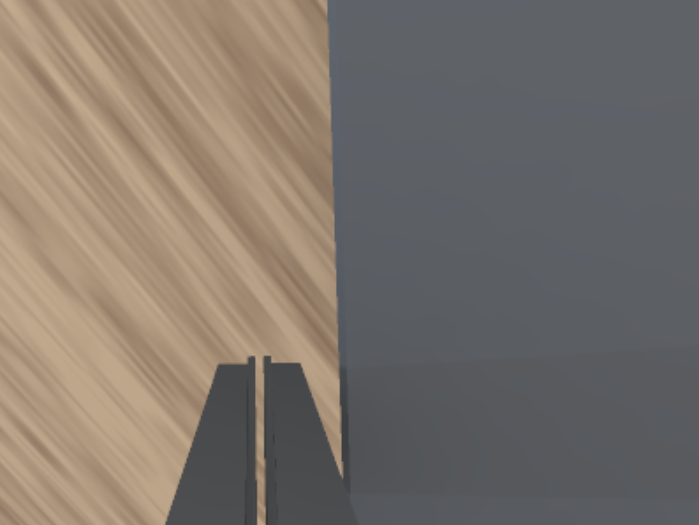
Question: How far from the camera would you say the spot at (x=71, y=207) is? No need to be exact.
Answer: 13 cm

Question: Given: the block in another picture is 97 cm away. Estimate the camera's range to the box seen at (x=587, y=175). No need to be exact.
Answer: 9 cm

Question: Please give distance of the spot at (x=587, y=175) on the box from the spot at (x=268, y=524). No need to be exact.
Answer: 4 cm

